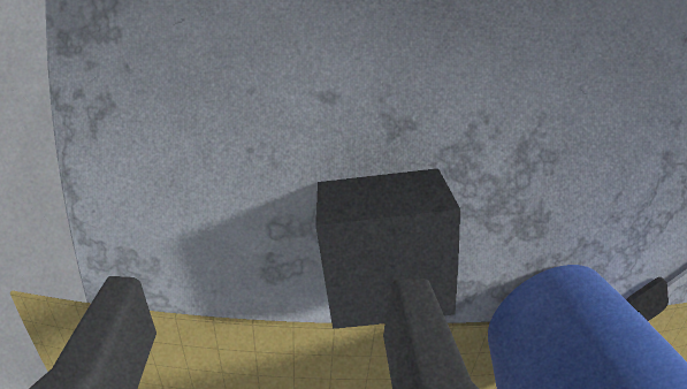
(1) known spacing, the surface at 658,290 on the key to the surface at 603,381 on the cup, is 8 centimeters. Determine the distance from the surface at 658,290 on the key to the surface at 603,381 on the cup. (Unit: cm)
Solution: 8 centimeters
